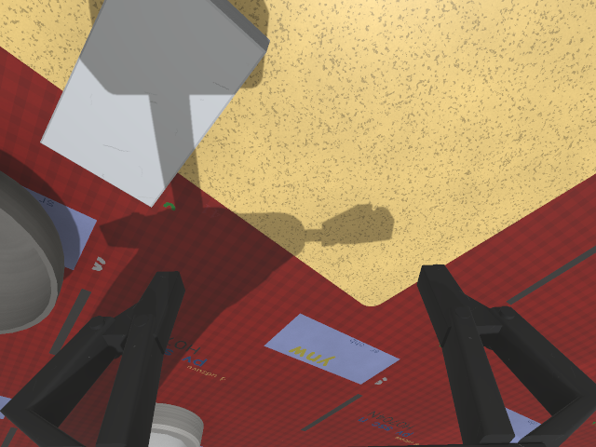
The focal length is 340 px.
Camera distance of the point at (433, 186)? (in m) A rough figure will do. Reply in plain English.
Its depth is about 0.19 m.
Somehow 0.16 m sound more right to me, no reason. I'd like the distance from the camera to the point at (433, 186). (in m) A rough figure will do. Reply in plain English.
I'd say 0.19 m.
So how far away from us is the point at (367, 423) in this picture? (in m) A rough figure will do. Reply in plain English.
That's 0.37 m.
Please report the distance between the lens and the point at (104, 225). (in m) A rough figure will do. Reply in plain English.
Roughly 0.21 m.
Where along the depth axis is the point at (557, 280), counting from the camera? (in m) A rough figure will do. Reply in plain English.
It's 0.24 m away.
